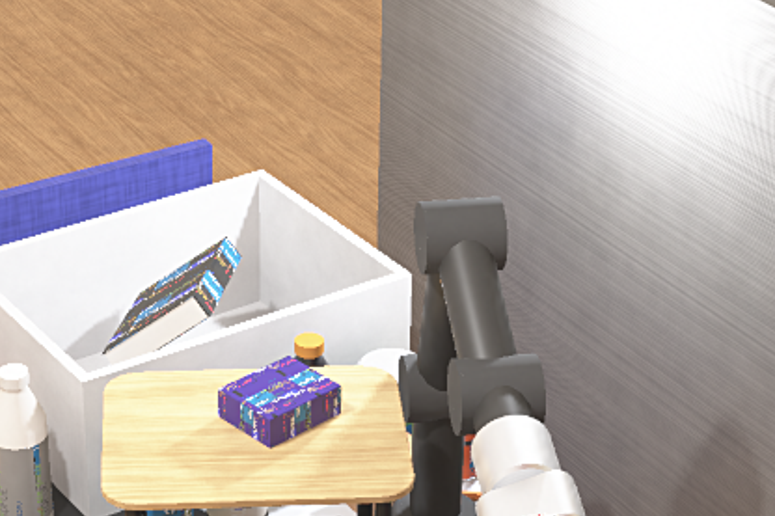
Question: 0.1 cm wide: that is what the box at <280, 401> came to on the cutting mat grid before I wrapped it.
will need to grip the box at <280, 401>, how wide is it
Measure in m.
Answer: 0.1 cm can't be right. It looks like about 0.1 m.

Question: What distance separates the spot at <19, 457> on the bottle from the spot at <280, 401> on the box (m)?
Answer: The distance is about 0.37 m.

